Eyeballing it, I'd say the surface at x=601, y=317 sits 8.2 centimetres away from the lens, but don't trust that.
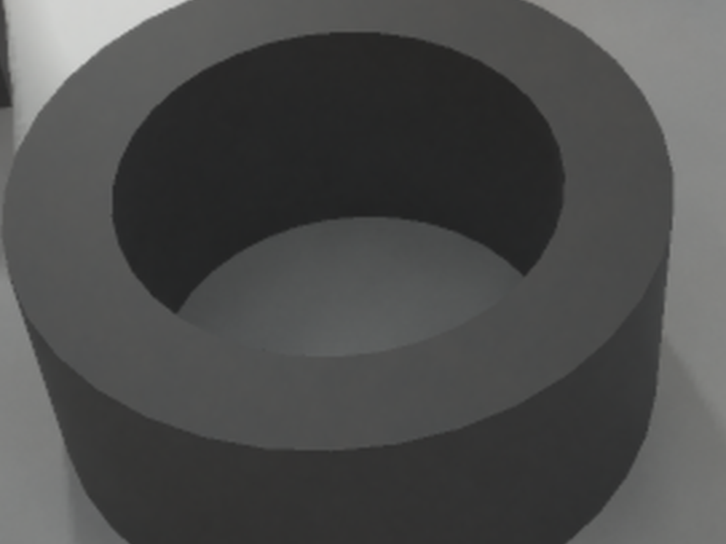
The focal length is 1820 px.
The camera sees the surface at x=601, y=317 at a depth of 28.5 centimetres.
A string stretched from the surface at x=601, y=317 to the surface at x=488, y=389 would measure 2.3 centimetres.
